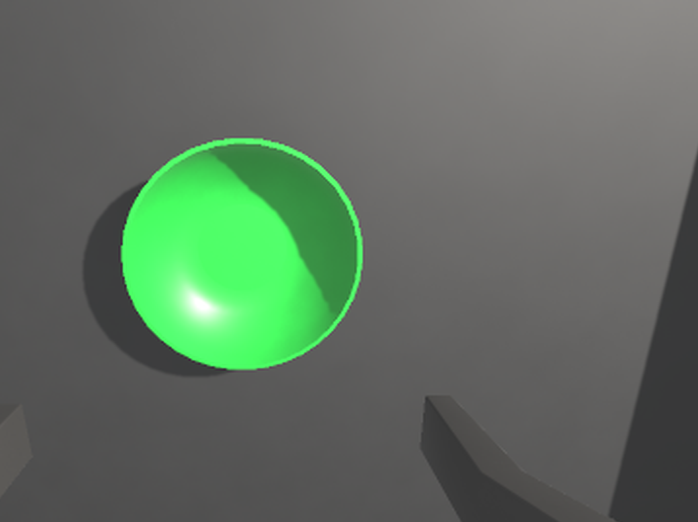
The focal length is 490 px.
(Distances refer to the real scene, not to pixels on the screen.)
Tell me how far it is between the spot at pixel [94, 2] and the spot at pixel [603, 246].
Approximately 16.2 inches
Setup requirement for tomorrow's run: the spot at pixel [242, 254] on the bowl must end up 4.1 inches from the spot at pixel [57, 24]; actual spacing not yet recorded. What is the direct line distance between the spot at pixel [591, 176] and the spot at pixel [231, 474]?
Approximately 15.4 inches
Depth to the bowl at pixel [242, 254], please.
Approximately 14.7 inches
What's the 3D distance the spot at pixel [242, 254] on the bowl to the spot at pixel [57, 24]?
Approximately 7.4 inches
